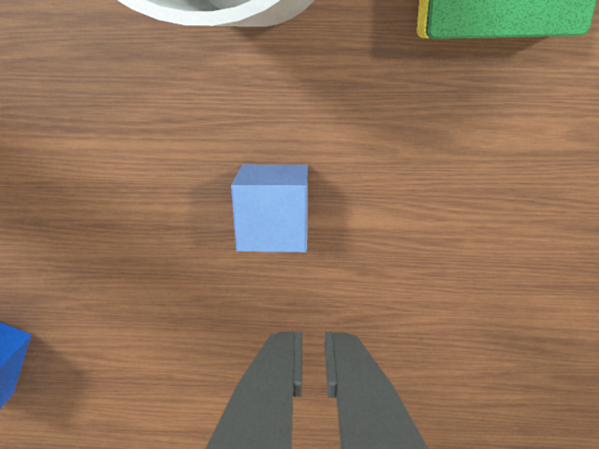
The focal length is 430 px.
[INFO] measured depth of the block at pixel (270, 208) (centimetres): 20.8
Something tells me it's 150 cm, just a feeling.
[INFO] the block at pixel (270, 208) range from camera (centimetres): 20.8
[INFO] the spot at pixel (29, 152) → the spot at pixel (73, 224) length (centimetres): 4.7
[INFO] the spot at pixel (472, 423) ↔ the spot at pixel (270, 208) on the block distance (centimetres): 23.3
